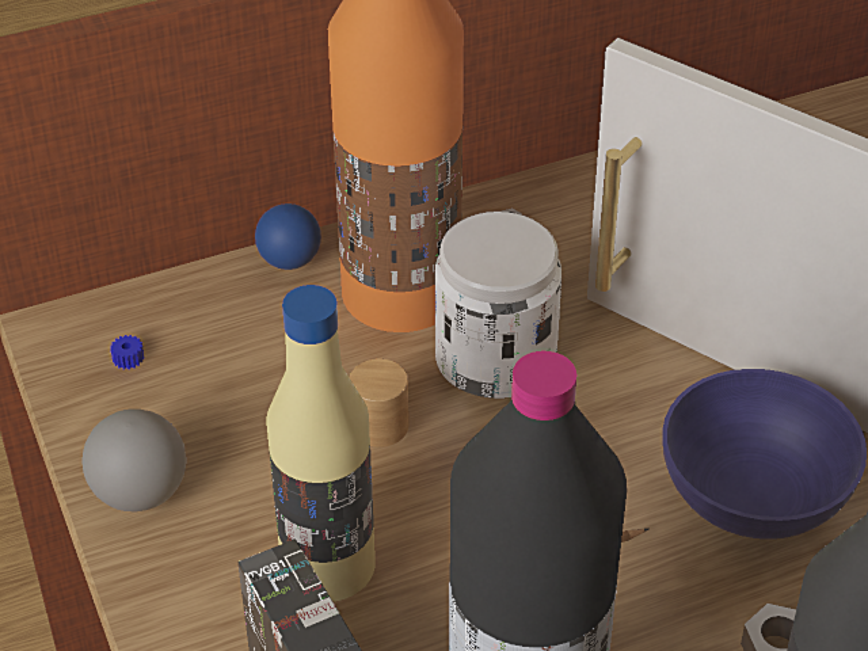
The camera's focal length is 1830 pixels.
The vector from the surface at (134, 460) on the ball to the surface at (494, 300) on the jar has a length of 25.4 cm.
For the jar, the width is 8.3 cm.
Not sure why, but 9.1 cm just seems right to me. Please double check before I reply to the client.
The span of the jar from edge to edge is 8.3 cm.
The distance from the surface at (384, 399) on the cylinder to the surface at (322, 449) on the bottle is 16.3 cm.
